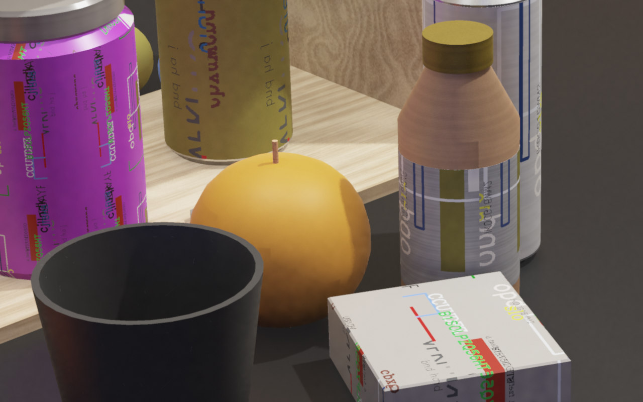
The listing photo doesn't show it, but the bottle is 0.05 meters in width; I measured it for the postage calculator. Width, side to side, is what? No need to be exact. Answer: 0.05 meters
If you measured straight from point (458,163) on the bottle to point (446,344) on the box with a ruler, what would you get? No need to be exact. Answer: about 0.08 meters
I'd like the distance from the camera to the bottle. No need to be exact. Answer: about 0.9 meters
